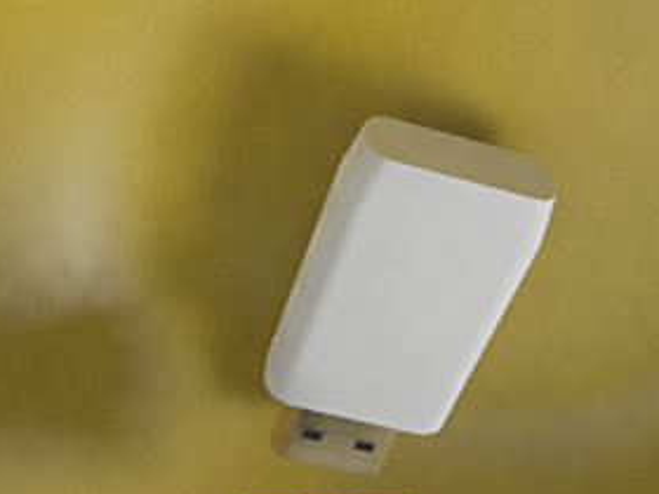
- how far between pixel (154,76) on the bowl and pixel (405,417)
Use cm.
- 4.7 cm
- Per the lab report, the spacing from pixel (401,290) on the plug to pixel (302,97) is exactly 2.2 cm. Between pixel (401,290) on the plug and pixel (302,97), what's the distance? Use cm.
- 2.2 cm
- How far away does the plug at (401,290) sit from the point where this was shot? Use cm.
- 10.4 cm
